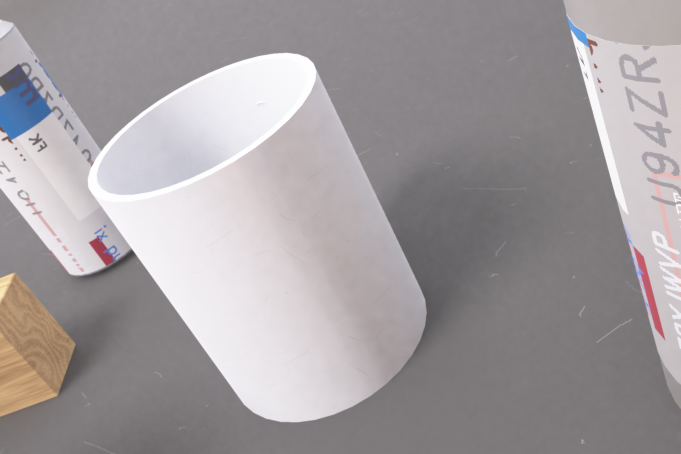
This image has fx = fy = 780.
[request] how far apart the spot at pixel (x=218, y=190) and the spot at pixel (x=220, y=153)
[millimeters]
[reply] 83 millimeters
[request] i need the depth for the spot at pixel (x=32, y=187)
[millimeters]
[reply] 394 millimeters
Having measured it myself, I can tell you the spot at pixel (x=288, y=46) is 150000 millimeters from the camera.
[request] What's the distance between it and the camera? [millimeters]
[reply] It looks closer to 597 millimeters, so I'd double-check that 150000 millimeters.
